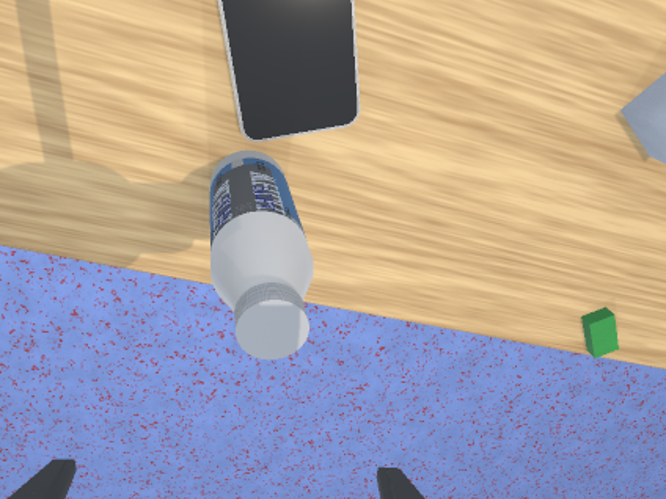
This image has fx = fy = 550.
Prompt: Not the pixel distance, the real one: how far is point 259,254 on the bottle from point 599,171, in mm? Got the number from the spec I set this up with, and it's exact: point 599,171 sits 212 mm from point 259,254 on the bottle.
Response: 212

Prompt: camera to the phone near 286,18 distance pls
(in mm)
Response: 238

